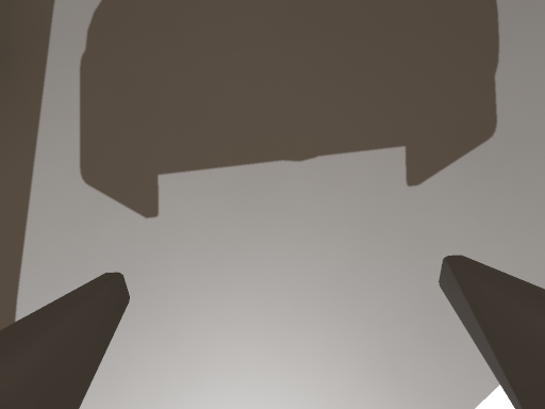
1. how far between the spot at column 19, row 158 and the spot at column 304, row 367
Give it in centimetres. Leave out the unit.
14.5
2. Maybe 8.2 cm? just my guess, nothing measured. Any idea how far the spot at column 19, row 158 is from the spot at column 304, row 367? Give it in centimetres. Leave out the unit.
14.5
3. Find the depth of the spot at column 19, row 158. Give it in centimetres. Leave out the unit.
13
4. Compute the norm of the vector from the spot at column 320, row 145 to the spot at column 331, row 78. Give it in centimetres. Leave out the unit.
3.1
